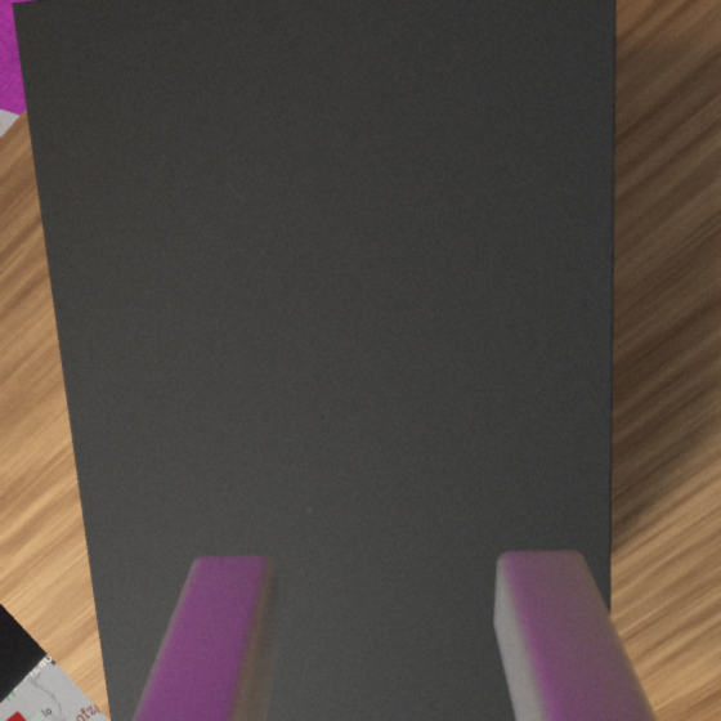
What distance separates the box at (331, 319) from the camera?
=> 7.6 inches
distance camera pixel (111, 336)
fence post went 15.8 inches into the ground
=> 8 inches
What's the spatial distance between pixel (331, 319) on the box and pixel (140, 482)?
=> 3.3 inches
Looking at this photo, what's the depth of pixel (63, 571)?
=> 12.7 inches
